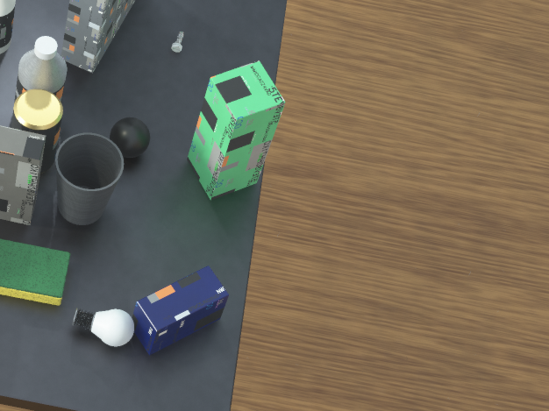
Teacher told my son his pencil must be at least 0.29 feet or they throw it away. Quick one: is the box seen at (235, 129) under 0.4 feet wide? Yes
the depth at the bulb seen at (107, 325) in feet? 7.3 feet
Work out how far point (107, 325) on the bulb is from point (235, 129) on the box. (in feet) 1 foot
